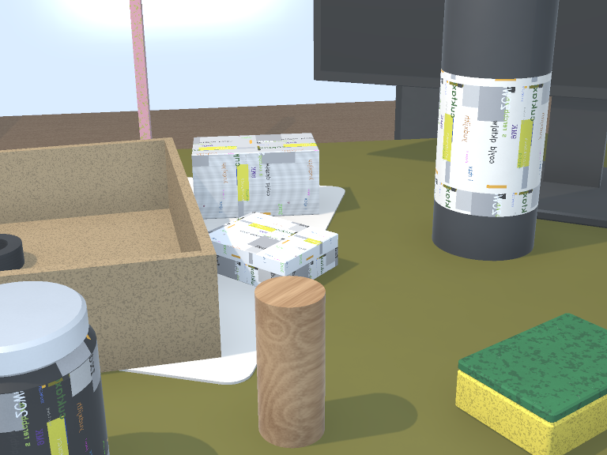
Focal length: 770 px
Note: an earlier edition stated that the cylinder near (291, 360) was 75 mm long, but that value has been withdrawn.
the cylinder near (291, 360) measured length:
94 mm.
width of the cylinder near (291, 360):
36 mm.
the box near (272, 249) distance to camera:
608 mm.
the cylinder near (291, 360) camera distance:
406 mm.
